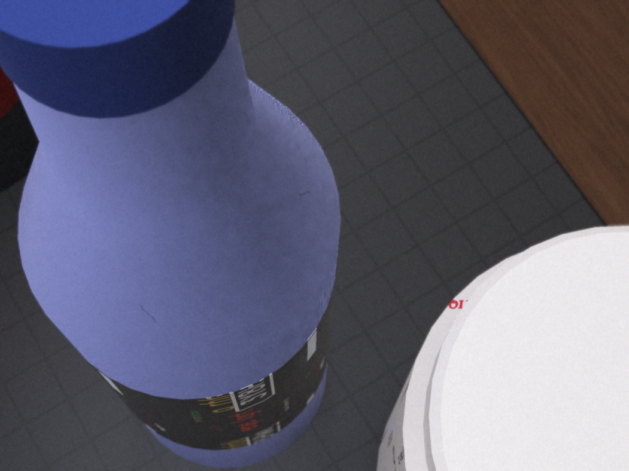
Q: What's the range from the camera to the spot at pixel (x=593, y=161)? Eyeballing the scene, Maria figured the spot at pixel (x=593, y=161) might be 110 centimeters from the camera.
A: 130.9 centimeters.
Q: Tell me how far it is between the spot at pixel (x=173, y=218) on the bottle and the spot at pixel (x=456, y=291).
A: 19.6 centimeters.
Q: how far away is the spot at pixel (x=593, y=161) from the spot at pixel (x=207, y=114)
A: 122.4 centimeters.
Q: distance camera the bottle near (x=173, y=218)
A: 15.8 centimeters.
